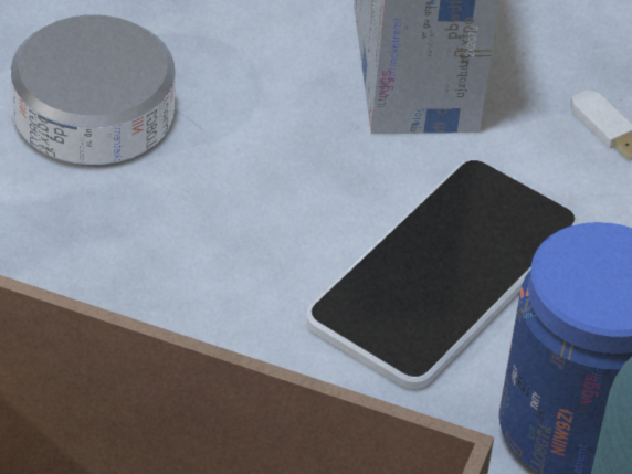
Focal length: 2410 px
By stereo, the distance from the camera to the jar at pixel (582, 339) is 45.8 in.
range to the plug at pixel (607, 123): 55.8 in.
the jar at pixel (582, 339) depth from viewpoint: 45.8 in.
